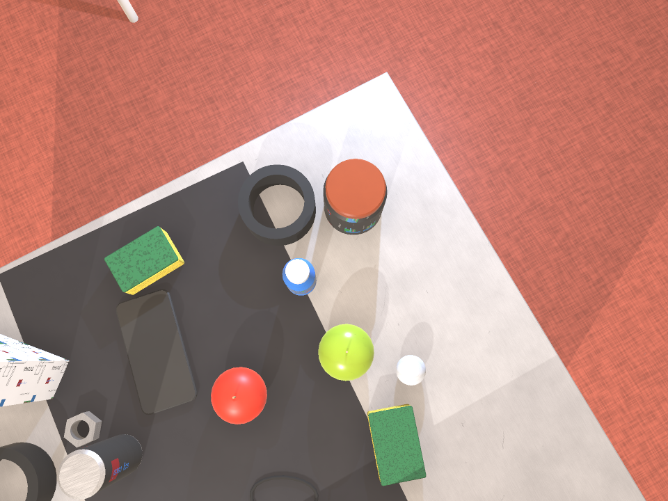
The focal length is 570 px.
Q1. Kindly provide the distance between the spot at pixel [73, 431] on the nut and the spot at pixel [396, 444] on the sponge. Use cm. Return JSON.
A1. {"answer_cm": 42.6}

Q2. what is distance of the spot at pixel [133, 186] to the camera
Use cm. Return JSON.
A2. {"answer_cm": 164.9}

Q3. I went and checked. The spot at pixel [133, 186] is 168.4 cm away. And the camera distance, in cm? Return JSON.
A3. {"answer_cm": 168.4}

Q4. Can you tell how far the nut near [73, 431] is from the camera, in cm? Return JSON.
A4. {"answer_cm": 77.1}

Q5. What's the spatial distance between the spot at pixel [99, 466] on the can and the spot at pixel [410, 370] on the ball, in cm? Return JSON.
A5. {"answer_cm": 39.5}

